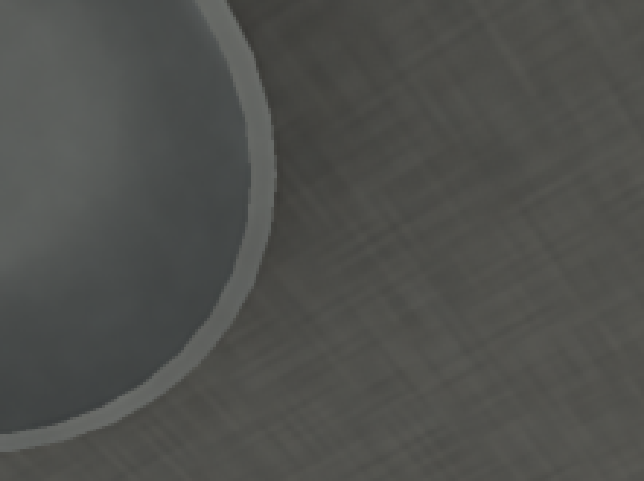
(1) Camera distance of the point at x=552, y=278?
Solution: Relative to the camera, the point at x=552, y=278 sits at a depth of 178 millimeters.
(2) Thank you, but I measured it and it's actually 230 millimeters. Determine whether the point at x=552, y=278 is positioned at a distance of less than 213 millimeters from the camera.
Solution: No
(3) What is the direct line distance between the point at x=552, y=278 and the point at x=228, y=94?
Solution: Going straight from the point at x=552, y=278 to the point at x=228, y=94 covers 81 millimeters.
